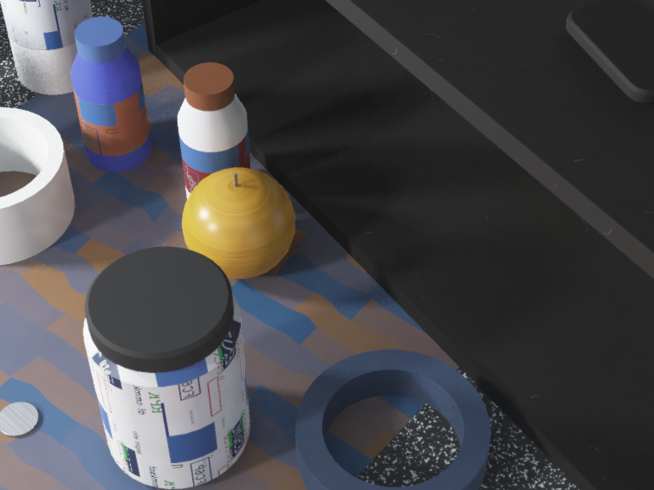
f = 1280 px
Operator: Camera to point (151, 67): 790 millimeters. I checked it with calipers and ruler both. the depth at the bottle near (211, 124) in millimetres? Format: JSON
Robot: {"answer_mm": 655}
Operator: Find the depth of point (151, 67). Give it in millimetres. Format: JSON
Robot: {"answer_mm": 790}
